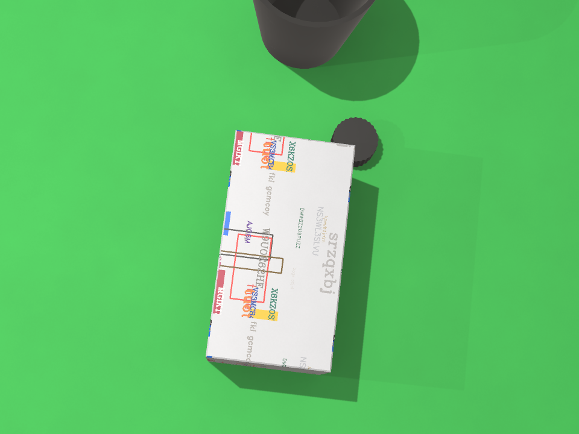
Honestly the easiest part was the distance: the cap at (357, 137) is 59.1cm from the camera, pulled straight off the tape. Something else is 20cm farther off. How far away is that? 79.1cm.
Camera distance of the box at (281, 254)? 52.1cm.
